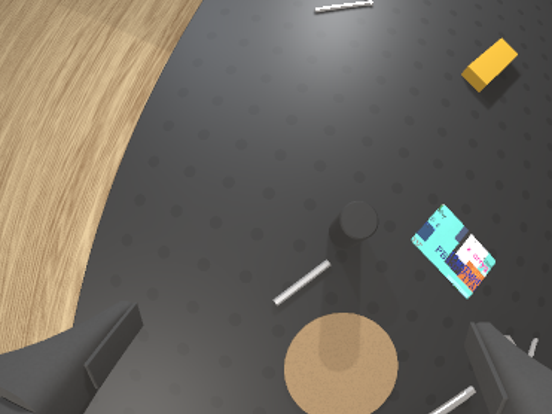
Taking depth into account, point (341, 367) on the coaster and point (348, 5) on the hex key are 40 cm apart.
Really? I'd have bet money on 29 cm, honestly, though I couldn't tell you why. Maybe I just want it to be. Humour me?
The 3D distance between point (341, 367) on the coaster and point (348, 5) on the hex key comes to 40 cm.
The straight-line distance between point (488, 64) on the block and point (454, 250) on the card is 23 cm.
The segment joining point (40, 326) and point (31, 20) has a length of 135 cm.
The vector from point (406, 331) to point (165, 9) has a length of 150 cm.
